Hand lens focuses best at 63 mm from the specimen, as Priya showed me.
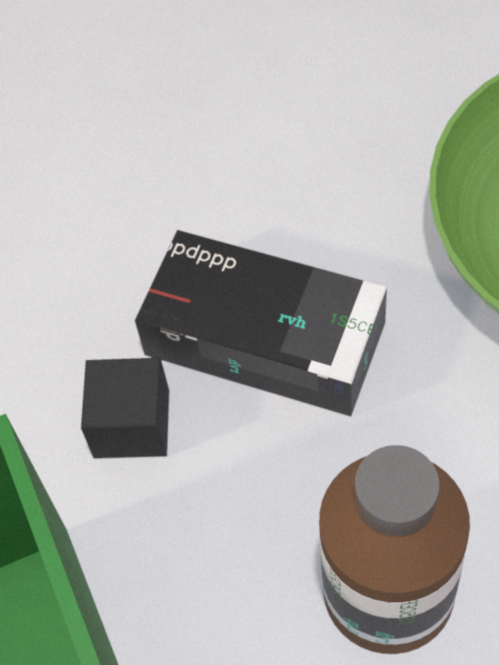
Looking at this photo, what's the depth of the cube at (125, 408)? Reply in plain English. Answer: The cube at (125, 408) is at a depth of 578 mm.
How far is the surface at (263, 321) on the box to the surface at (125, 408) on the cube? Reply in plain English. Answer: From the surface at (263, 321) on the box to the surface at (125, 408) on the cube it is 75 mm.
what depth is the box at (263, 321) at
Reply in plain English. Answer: Along the camera's viewing axis, the box at (263, 321) is 594 mm out.
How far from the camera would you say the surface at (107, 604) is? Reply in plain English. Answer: The scene depth at the surface at (107, 604) is 569 mm.
